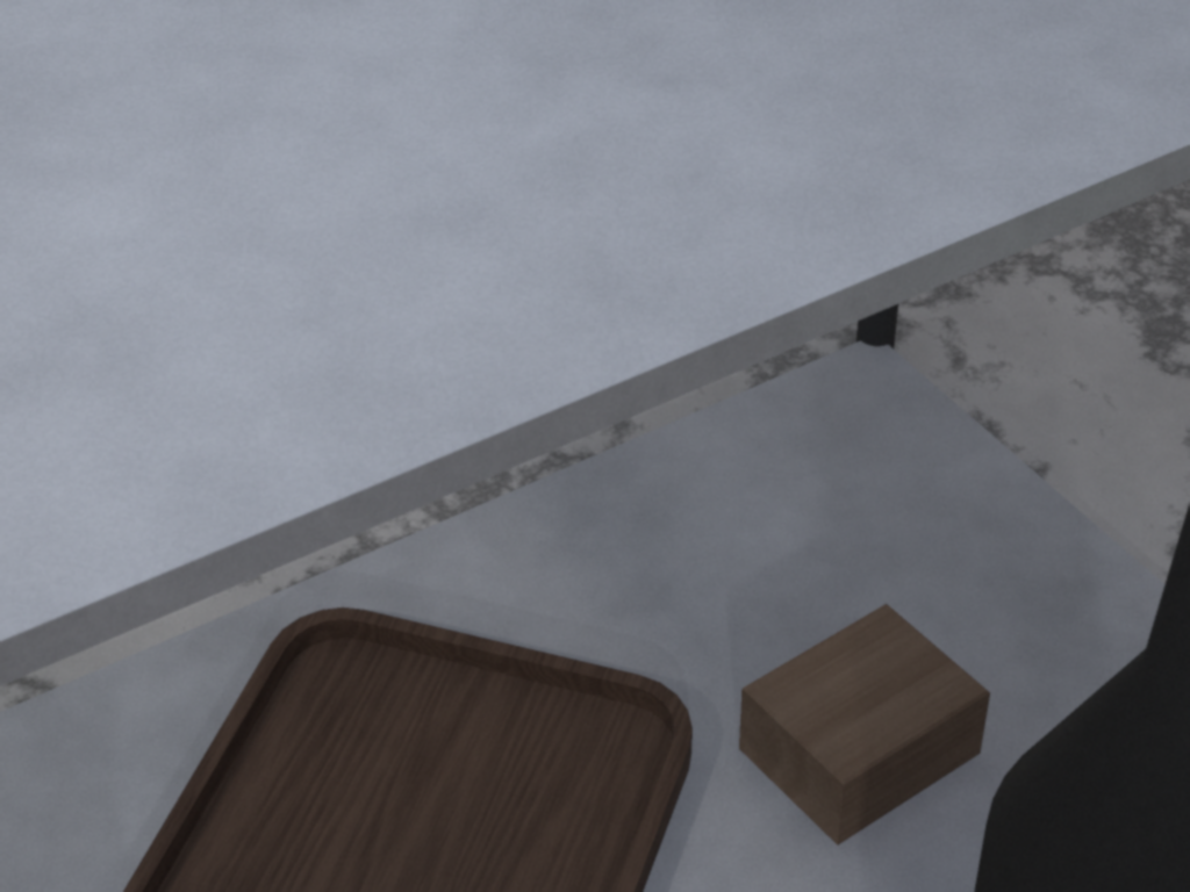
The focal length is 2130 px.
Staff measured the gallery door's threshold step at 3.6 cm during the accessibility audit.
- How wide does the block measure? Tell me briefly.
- The width of the block is 6.6 cm.
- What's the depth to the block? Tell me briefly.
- The camera sees the block at a depth of 63.2 cm.
